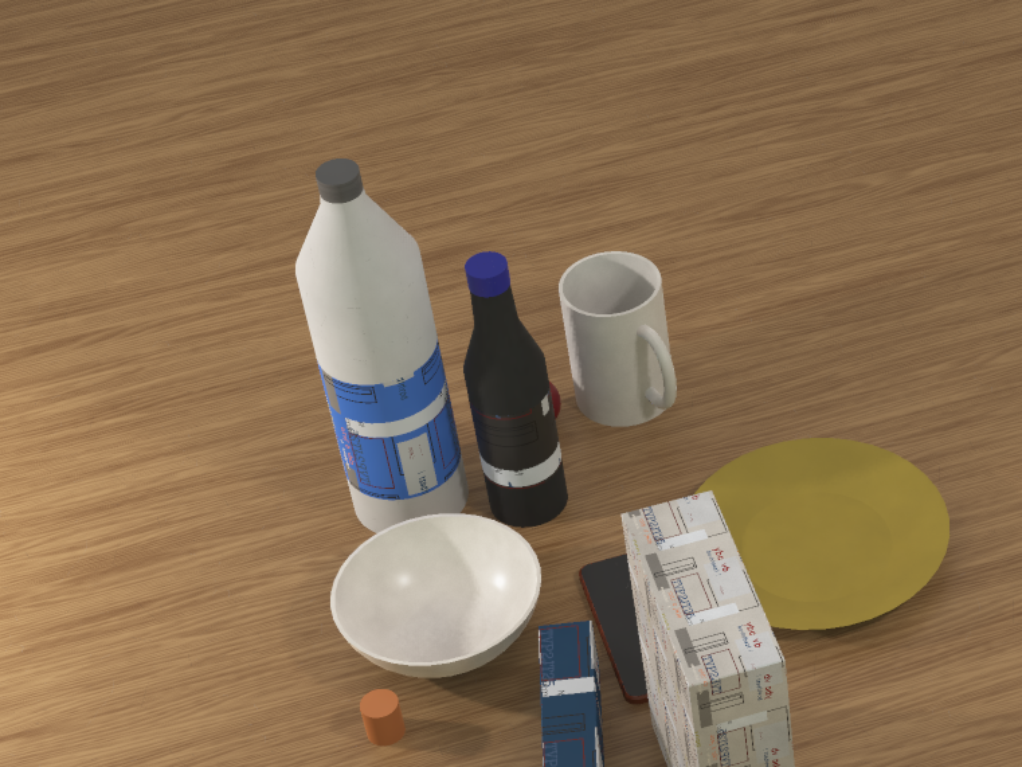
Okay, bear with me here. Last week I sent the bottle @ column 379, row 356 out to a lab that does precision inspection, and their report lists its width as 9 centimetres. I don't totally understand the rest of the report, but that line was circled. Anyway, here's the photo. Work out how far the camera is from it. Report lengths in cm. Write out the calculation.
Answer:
Real span = 9.0 cm (as stated)
Edge pixels: (315, 355), (434, 326)
Span in pixels = sqrt((434 - 315)^2 + (355 - 326)^2) = 122 px
Focal length ≈ 2560 px
Depth = focal length * real span / span in pixels = 2560 * 9.0 / 122 = 188.9 cm
